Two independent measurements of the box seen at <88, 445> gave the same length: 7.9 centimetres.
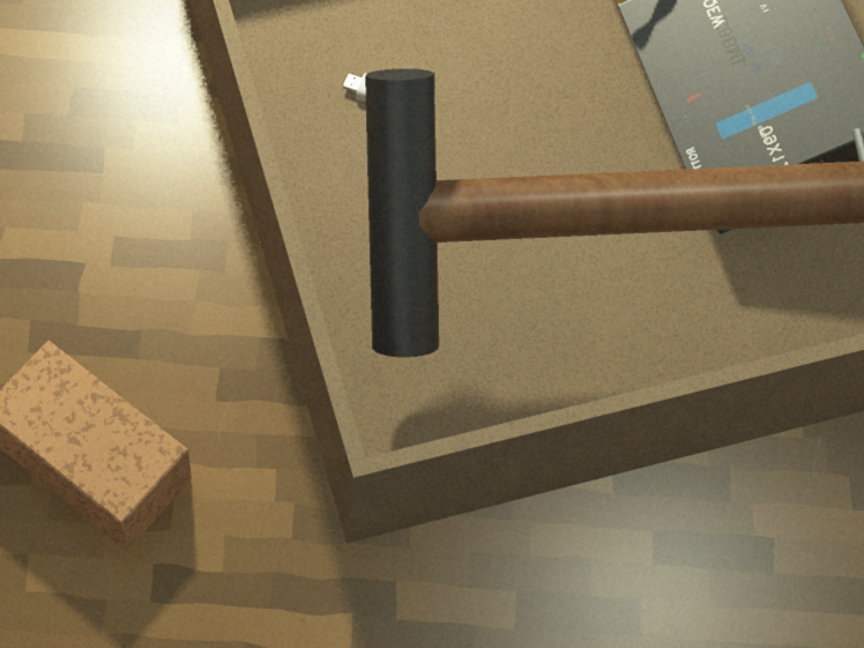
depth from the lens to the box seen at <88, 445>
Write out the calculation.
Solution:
Physical span = 7.9 cm (as stated)
Opposite edges: (9, 380), (165, 507)
Apparent span = sqrt((165 - 9)^2 + (507 - 380)^2) = 201 px
Focal length: about 1910 px
Distance from the camera = focal length * physical span / apparent span = 1910 * 7.9 / 201 = 75.1 cm
